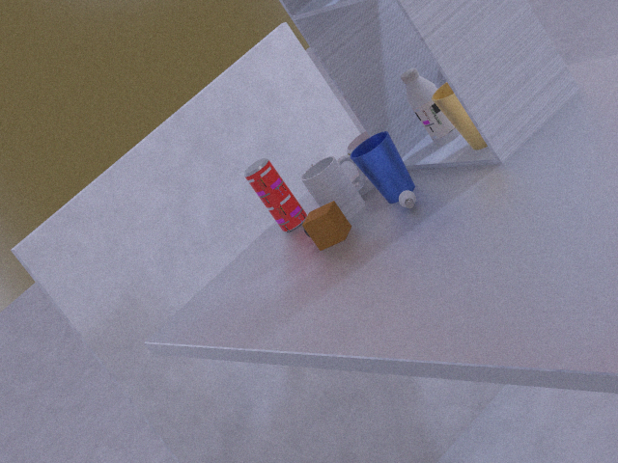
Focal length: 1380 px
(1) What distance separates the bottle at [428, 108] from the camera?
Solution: 2.33 metres.
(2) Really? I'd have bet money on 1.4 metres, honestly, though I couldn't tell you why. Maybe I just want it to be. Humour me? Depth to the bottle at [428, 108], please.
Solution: 2.33 metres.
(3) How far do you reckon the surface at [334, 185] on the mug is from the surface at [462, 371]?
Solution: 0.72 metres.
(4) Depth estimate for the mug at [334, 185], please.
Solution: 2.33 metres.
